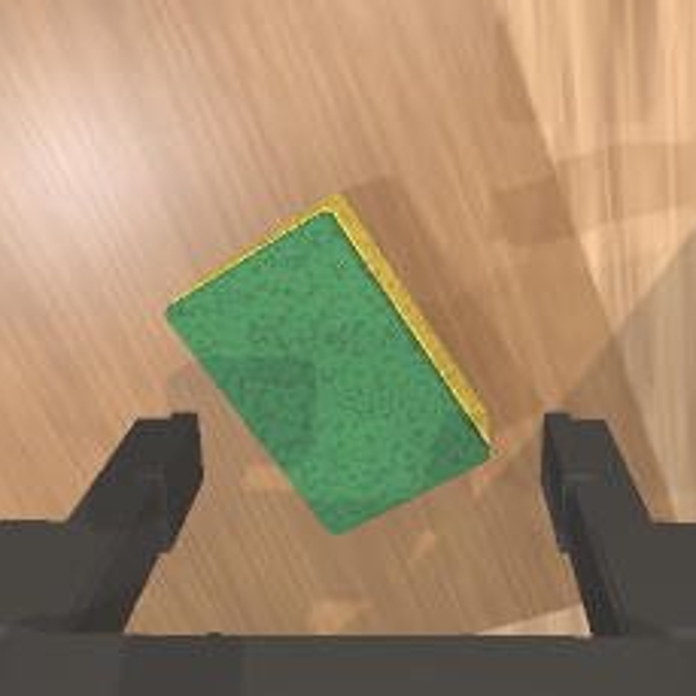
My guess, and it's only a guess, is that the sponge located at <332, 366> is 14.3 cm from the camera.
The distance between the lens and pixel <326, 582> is 34.6 cm.
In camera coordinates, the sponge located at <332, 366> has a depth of 26.9 cm.
